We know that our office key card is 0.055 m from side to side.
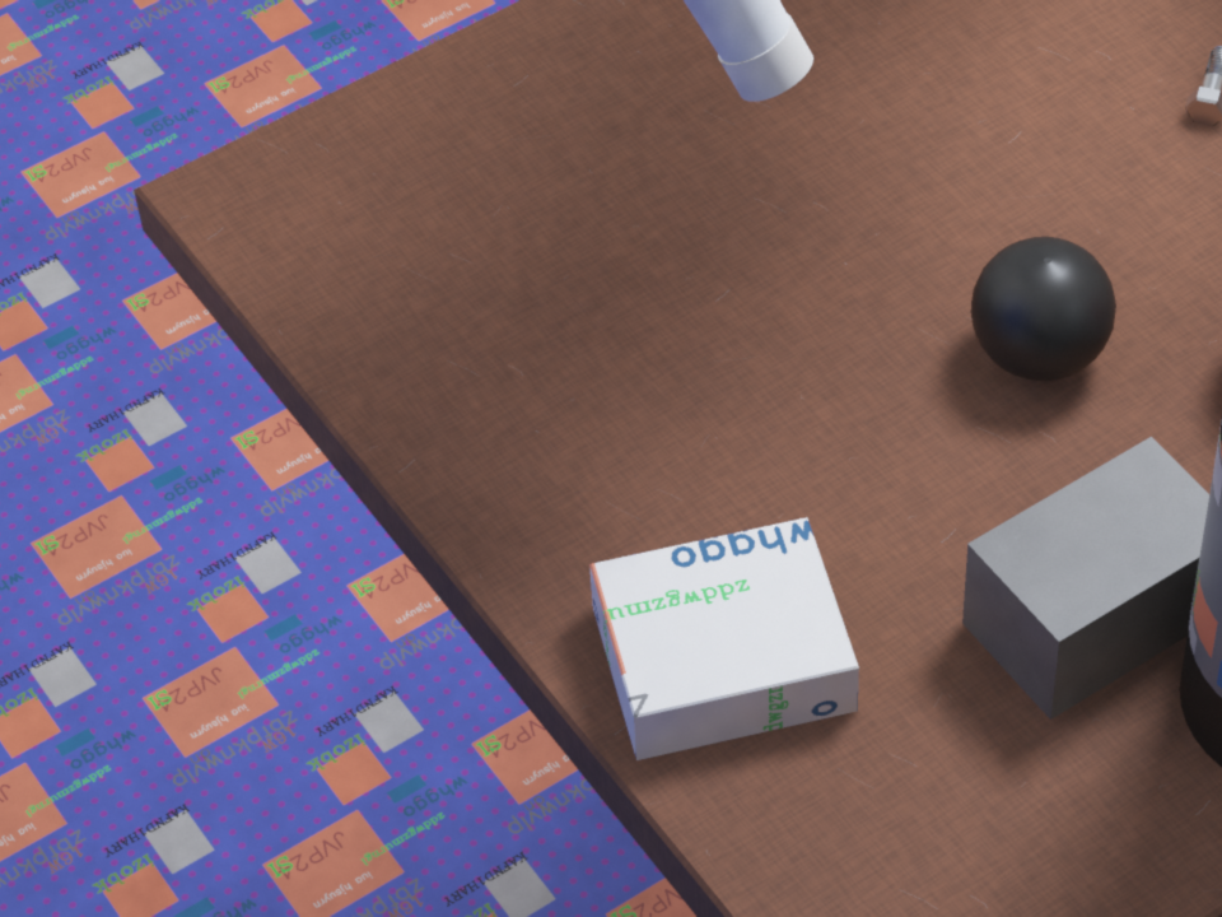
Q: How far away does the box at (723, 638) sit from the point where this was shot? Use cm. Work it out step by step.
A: Real size: about 8.8 cm
Opposite edges: (609, 663), (839, 612)
Size in pixels = sqrt((839 - 609)^2 + (663 - 612)^2) = 236 px
Focal length: about 3360 px
Depth = focal length * real size / size in pixels = 3360 * 8.8 / 236 = 125.3 cm
